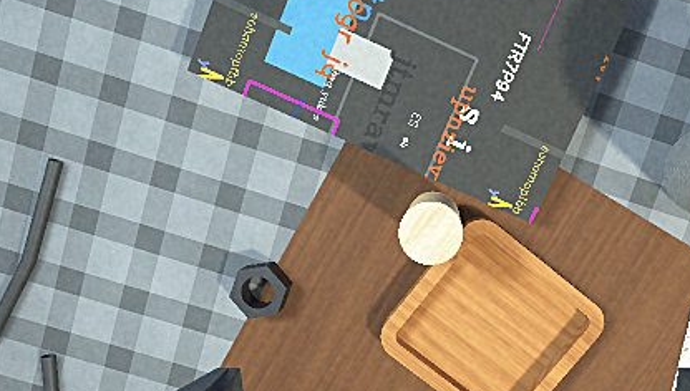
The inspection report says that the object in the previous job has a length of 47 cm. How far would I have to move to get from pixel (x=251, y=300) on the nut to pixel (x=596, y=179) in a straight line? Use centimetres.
~19.1 cm

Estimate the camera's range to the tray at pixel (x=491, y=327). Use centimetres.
~30.3 cm

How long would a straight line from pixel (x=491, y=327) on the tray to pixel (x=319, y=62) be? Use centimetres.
~16 cm

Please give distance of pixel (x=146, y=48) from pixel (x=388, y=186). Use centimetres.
~13.8 cm

